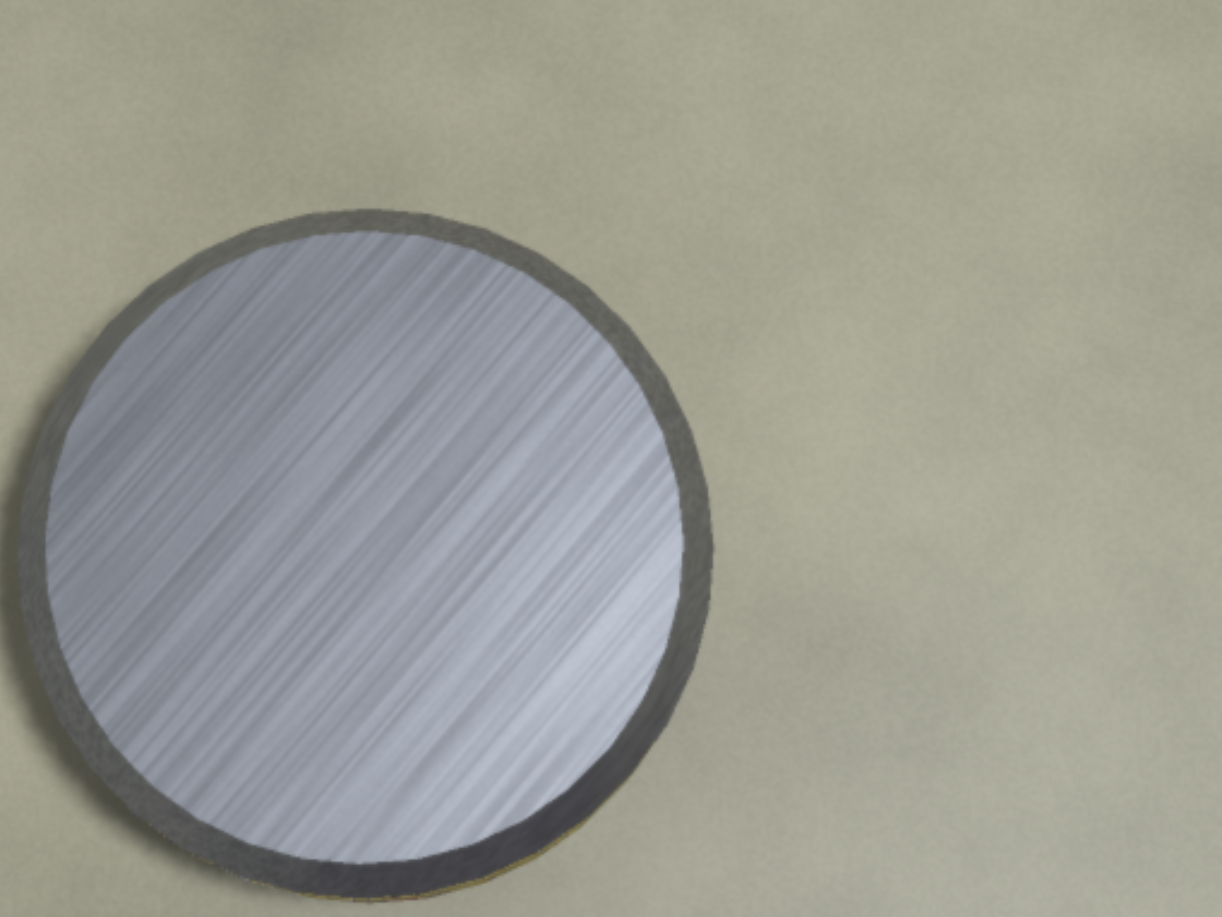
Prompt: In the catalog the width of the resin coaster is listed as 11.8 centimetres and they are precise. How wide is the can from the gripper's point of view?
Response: approx. 8.4 centimetres

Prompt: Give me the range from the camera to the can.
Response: approx. 32.9 centimetres

